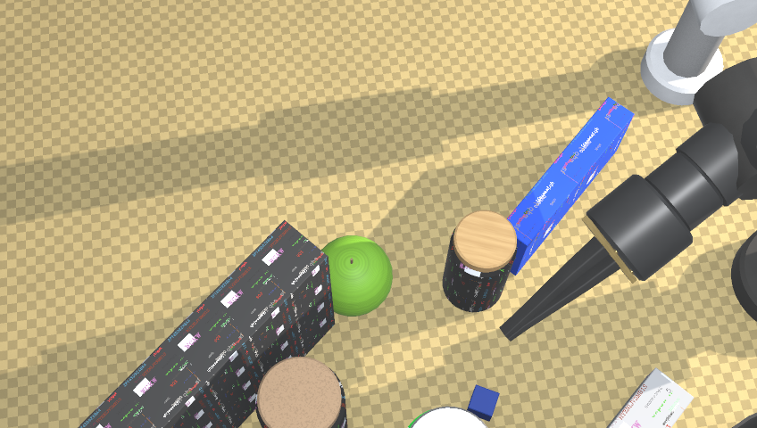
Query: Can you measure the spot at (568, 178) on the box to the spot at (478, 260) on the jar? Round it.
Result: 15 centimeters.
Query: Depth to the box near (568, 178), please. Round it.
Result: 104 centimeters.
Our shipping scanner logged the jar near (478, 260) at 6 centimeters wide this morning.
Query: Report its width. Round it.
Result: 6 centimeters.
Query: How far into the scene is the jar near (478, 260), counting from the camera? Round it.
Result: 93 centimeters.
